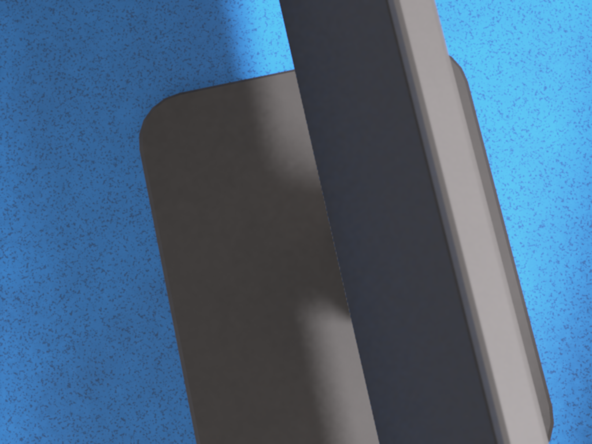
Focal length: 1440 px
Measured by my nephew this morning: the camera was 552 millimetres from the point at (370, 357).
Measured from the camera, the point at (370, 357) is 552 millimetres away.
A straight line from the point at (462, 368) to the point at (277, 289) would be 407 millimetres long.
